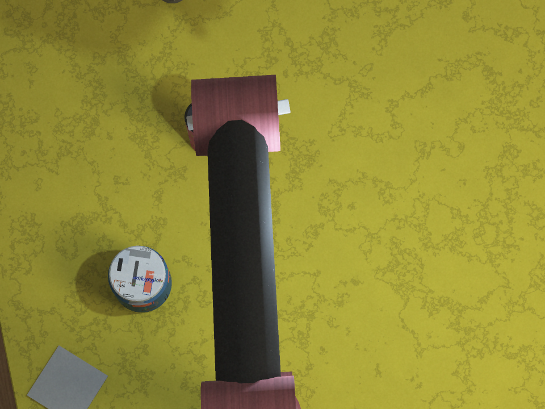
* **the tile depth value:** 255 centimeters.
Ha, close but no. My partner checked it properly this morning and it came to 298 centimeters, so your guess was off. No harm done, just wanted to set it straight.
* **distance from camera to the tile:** 298 centimeters.
